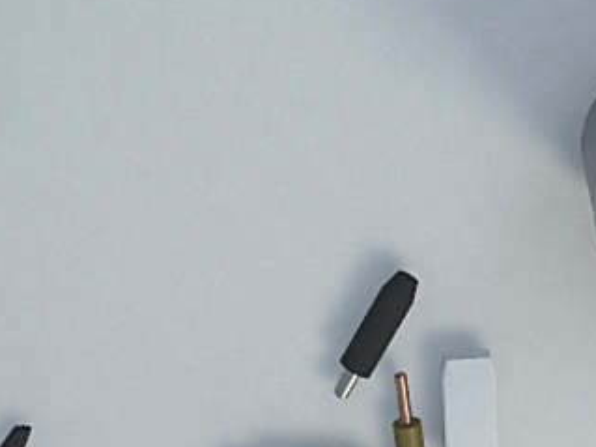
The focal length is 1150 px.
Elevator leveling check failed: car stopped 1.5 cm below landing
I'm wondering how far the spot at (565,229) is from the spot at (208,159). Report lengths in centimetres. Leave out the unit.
11.5
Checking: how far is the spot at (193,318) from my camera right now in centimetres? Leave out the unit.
37.8
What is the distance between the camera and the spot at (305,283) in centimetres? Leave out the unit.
37.3
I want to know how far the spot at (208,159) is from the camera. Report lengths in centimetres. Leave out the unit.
36.4
